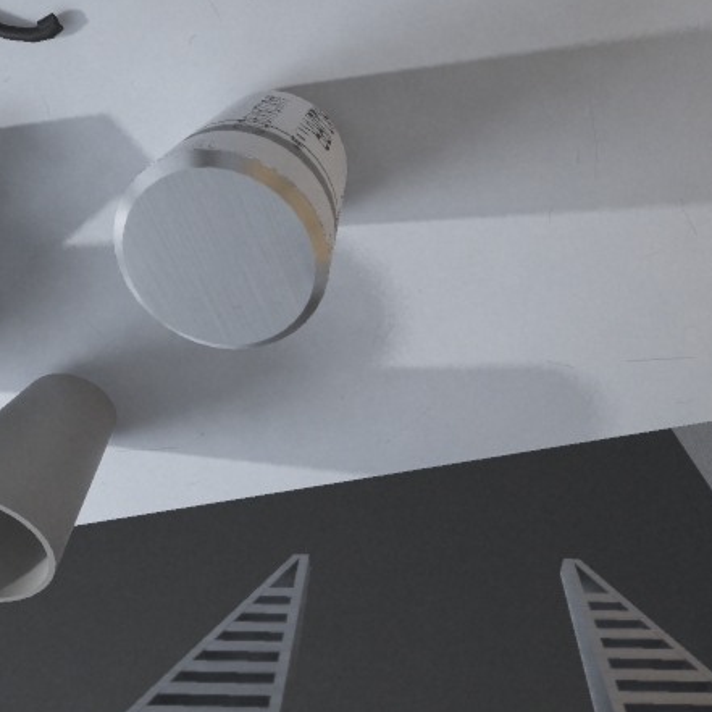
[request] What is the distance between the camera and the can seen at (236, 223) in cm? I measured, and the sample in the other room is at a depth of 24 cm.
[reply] 17.3
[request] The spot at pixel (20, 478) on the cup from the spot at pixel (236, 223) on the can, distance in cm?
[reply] 18.5
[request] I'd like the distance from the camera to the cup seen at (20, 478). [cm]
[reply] 27.7
